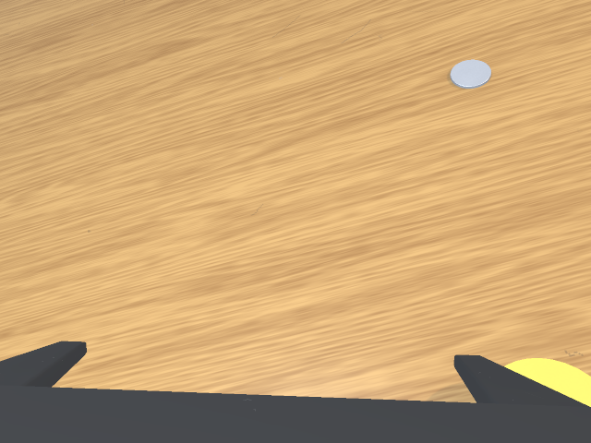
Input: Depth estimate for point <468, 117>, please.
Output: 0.282 m
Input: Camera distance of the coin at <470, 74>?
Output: 0.297 m
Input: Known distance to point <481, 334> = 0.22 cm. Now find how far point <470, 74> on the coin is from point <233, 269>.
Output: 0.183 m
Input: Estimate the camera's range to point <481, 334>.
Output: About 0.216 m, going by the photo. Is 0.22 cm a typo?
